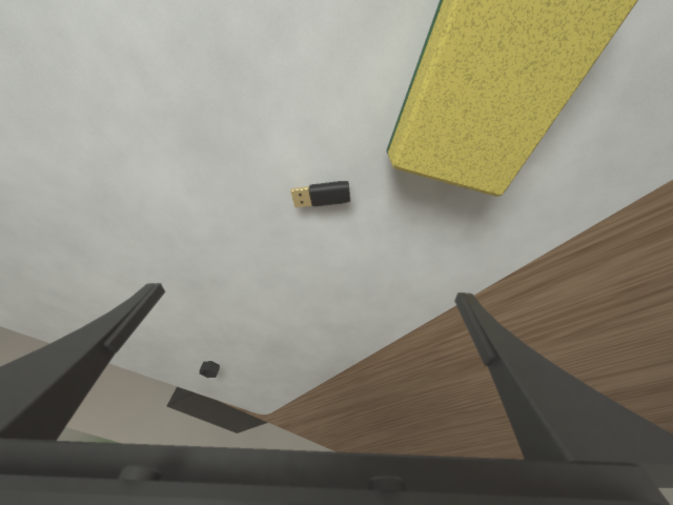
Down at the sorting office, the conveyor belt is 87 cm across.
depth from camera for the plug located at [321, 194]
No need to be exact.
Somewhere near 16 cm.
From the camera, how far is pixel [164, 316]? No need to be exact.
Maybe 25 cm.
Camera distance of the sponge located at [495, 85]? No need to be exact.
That's 11 cm.
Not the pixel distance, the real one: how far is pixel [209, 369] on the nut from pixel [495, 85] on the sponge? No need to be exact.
Roughly 35 cm in a straight line.
